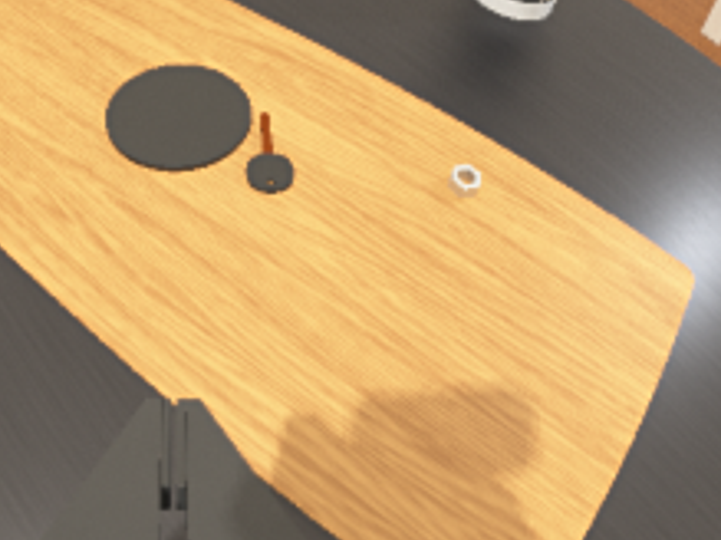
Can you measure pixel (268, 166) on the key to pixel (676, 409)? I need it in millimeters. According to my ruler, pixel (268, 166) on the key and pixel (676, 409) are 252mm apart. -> 252mm
